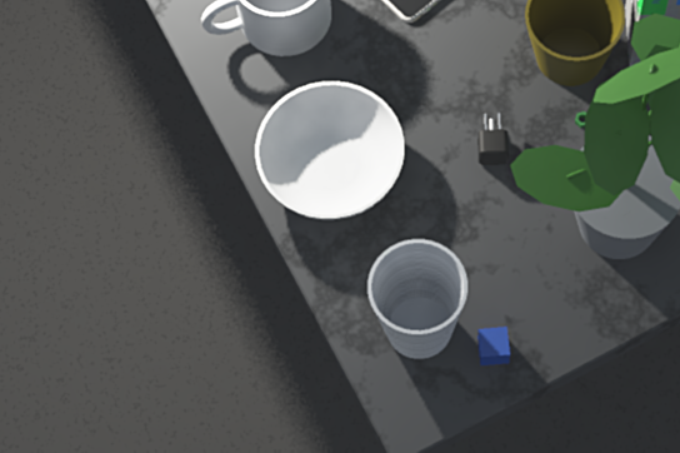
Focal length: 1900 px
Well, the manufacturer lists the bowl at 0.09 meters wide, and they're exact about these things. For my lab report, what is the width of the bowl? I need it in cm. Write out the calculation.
True size ≈ 9.0 cm (from the question)
Answer: 9.0 cm
